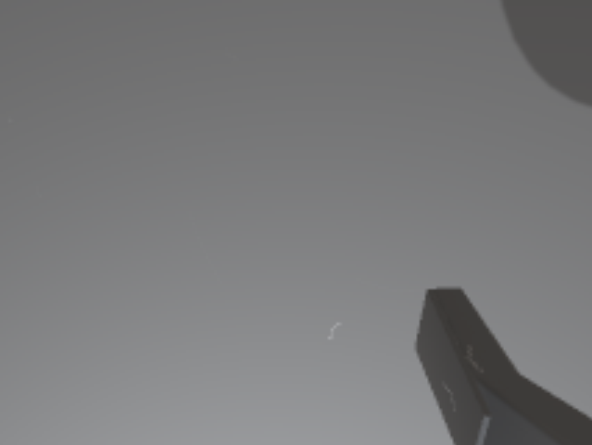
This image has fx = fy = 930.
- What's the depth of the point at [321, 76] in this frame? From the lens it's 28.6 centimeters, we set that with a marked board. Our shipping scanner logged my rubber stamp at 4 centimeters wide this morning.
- 28.6 centimeters.
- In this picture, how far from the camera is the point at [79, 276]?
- 29.8 centimeters.
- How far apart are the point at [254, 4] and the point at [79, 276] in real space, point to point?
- 10.2 centimeters.
